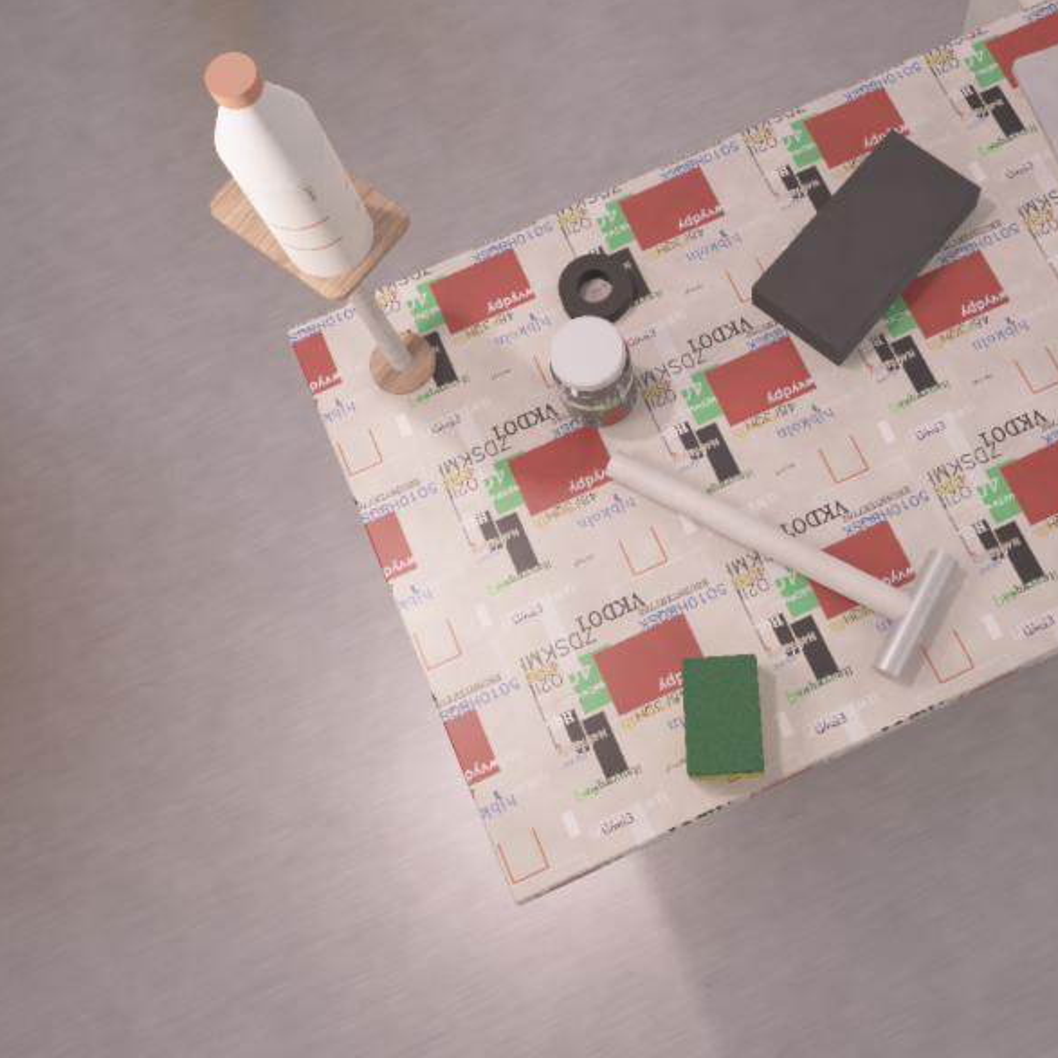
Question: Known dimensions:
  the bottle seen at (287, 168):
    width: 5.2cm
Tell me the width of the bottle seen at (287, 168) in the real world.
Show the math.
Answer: True size ≈ 5.2 cm, as given
Answer: 5.2 cm
